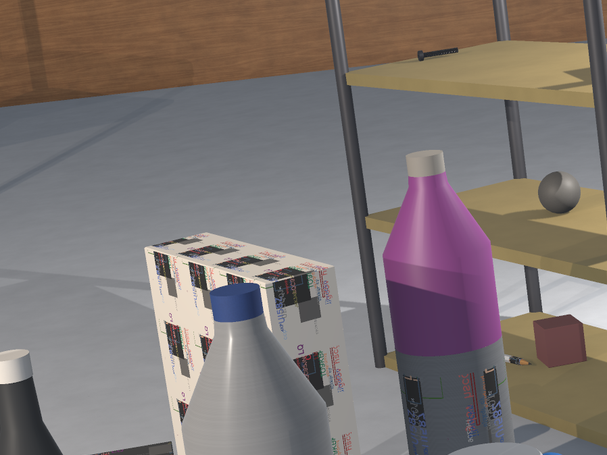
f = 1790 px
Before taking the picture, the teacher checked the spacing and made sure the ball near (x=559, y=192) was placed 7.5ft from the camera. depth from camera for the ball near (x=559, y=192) 7.5ft.
